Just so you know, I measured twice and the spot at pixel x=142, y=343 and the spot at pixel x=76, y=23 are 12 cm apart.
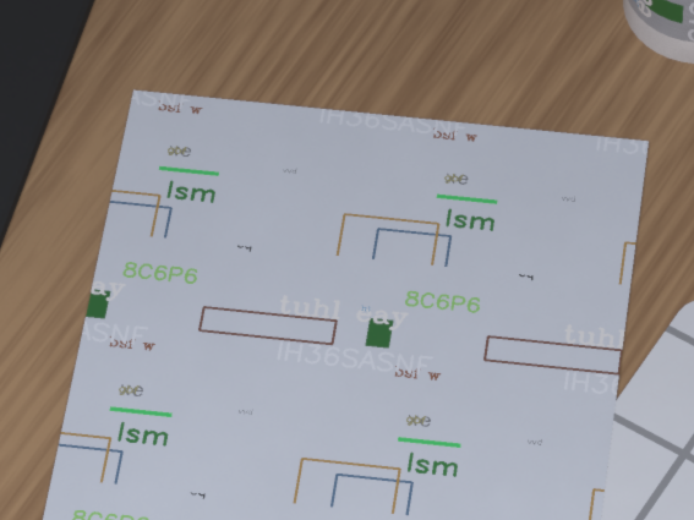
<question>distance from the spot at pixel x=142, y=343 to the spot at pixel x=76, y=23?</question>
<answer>I'll go with the given 12 cm.</answer>
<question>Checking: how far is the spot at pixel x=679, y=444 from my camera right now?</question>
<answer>It's 119 cm away.</answer>
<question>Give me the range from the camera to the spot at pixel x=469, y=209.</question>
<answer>The camera is 124 cm from the spot at pixel x=469, y=209.</answer>
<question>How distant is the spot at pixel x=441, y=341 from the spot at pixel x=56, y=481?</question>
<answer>It comes to 13 cm.</answer>
